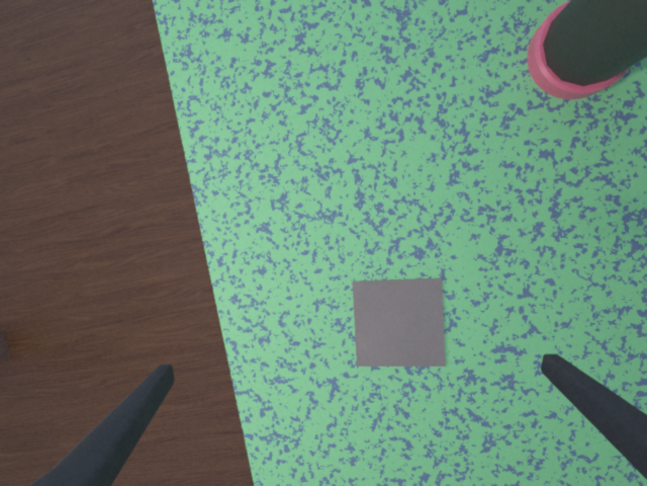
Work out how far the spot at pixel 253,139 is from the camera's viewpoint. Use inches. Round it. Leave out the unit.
15
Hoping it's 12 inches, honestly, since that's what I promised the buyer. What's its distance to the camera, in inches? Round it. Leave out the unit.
15
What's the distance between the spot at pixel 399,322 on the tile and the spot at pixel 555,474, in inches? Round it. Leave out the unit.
9
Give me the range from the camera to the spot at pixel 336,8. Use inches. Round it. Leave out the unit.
14
